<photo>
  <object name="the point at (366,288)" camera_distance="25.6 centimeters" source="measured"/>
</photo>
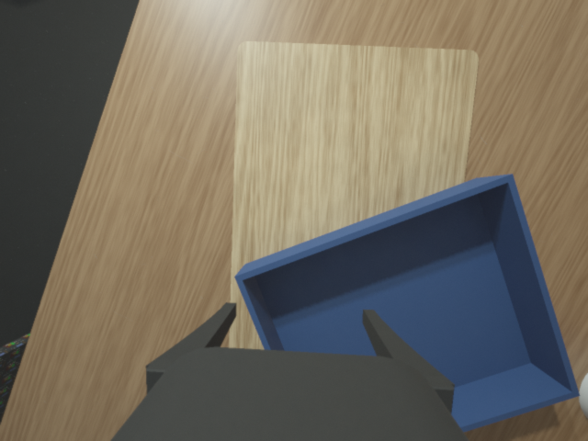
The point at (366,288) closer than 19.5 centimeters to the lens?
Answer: no
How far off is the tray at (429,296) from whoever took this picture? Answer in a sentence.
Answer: The depth is 25.5 centimeters.
